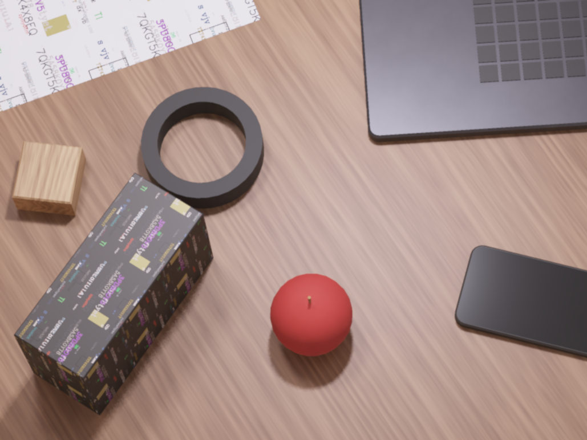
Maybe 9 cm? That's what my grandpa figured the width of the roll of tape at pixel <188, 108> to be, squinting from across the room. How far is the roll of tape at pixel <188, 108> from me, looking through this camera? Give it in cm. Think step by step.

Physical span ≈ 10.7 cm
Endpoints: (151, 113), (256, 177)
Apparent span = √((256 - 151)² + (177 - 113)²) = 123 px
Focal length ≈ 2170 px
Distance from the camera = focal length · physical span / apparent span = 2170 · 10.7 / 123 = 188.8 cm
